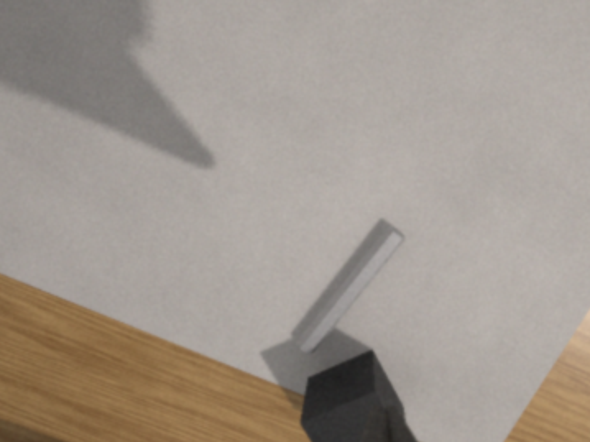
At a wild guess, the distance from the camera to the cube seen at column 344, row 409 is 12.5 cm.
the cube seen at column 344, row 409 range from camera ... 18.7 cm.
